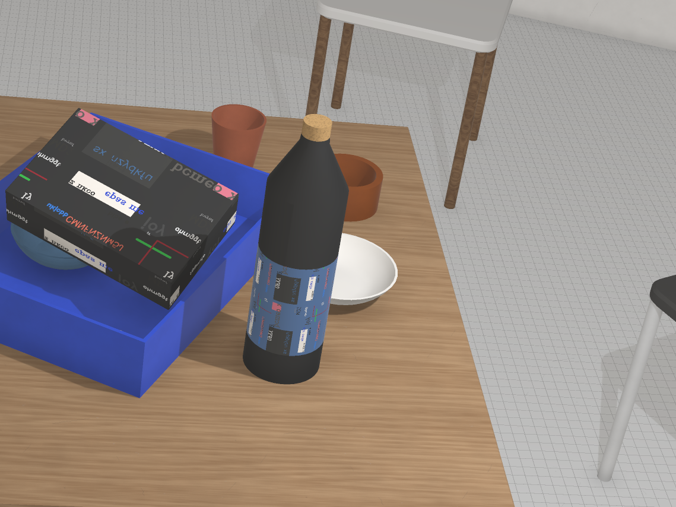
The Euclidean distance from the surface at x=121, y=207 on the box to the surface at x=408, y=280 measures 0.38 m.
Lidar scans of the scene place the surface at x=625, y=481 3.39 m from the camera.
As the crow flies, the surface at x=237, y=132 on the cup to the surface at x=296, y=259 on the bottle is 0.47 m.
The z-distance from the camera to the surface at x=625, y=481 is 3.39 m.
